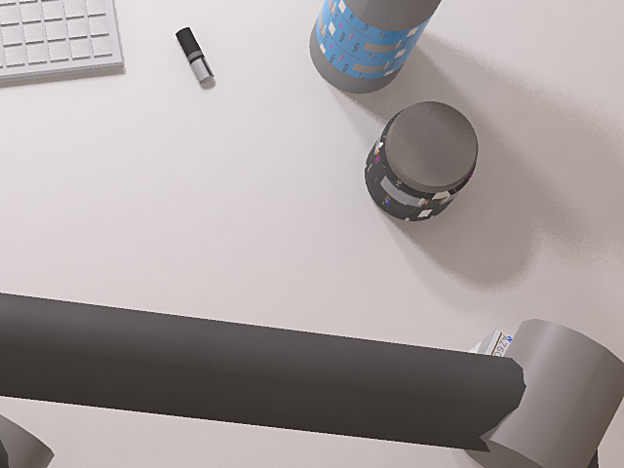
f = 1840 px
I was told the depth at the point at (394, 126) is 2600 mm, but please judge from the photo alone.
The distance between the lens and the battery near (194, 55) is 1628 mm.
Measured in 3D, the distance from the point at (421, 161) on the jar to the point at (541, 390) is 455 mm.
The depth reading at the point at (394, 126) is 1552 mm.
